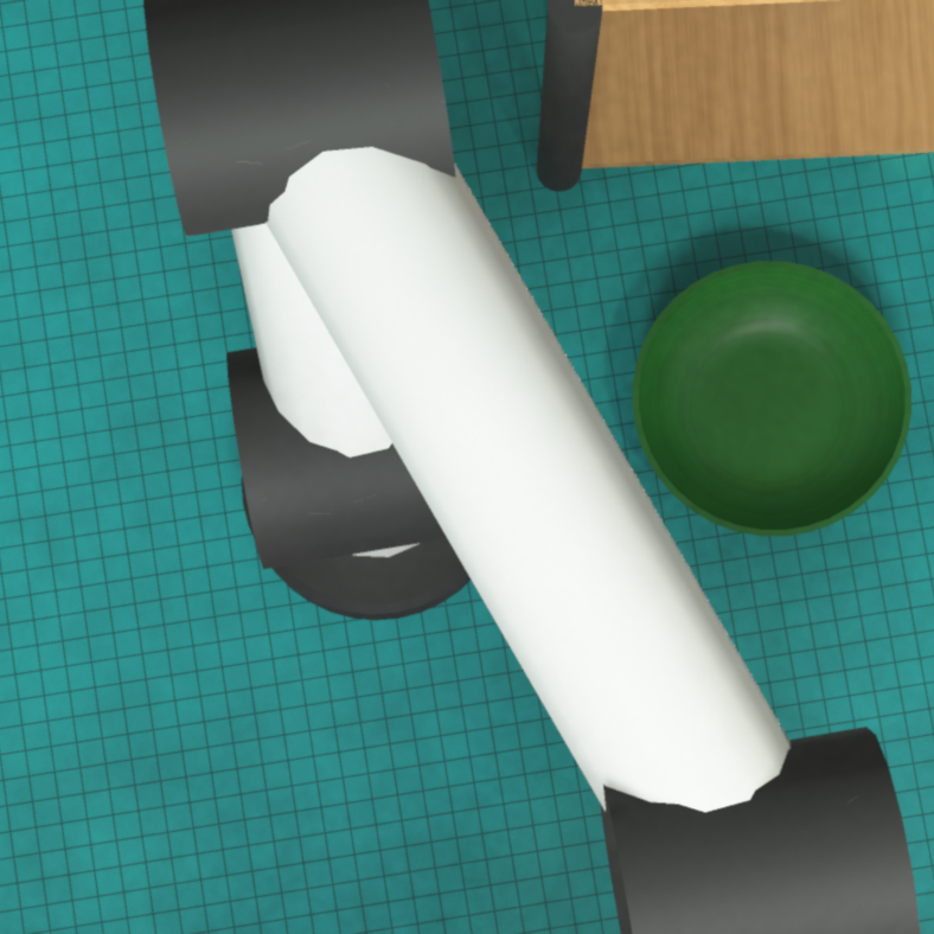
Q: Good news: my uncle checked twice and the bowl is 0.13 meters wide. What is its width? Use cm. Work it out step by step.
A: Real size ≈ 13.0 cm (from the question)
There's nothing to calculate: the width is 13.0 cm.
